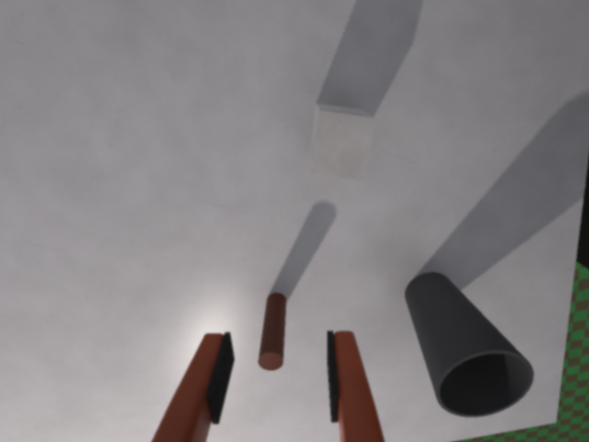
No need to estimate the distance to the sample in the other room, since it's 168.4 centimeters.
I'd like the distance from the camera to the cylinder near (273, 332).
roughly 29 centimeters
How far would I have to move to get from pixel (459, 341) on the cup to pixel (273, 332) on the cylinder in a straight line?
roughly 15.6 centimeters
